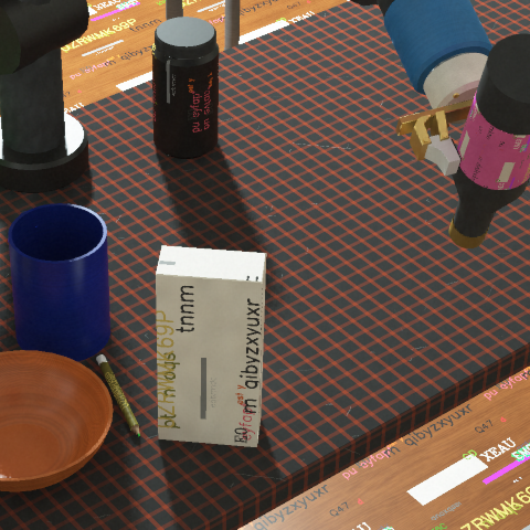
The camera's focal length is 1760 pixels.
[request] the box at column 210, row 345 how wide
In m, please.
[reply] 0.08 m
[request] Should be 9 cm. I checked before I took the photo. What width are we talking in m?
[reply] 0.09 m
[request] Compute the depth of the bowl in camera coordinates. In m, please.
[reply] 1.6 m
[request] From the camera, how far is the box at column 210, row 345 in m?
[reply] 1.5 m
